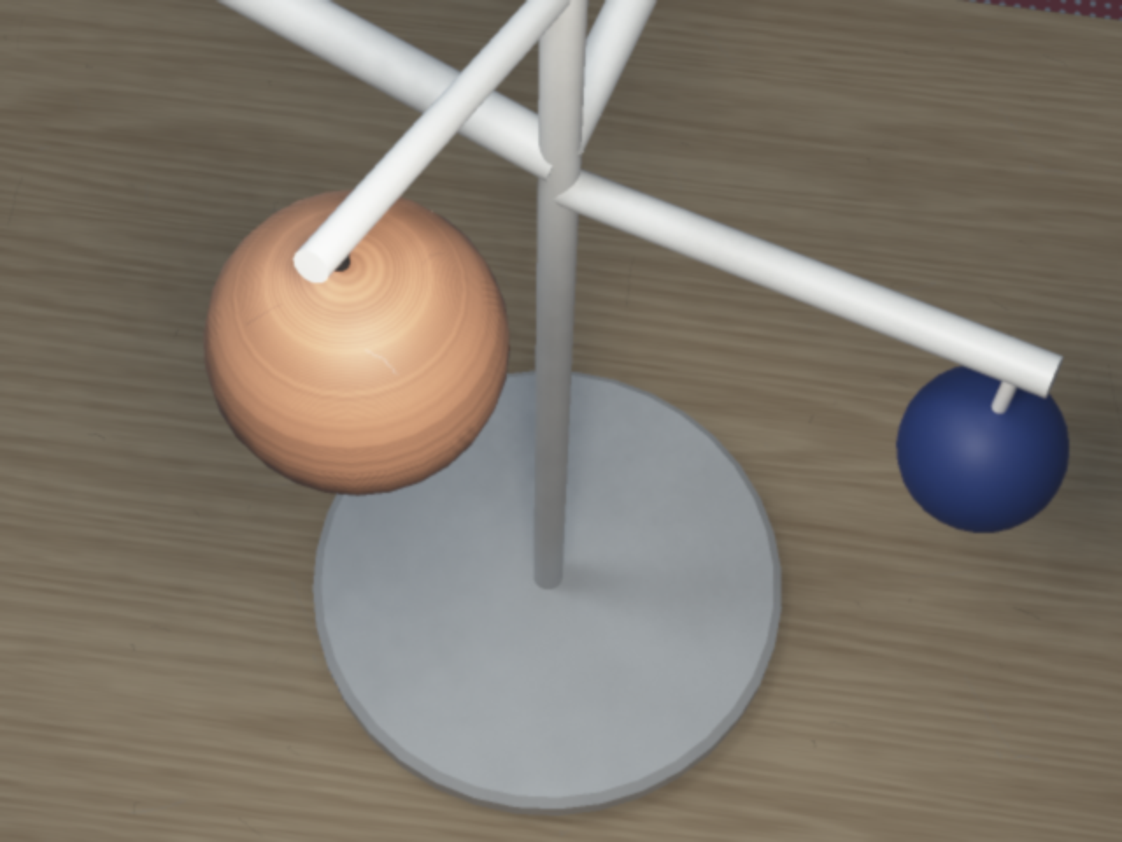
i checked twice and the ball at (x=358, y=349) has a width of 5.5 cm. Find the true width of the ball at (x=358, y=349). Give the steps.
True size = 5.5 cm (as stated)
So the width is 5.5 cm.
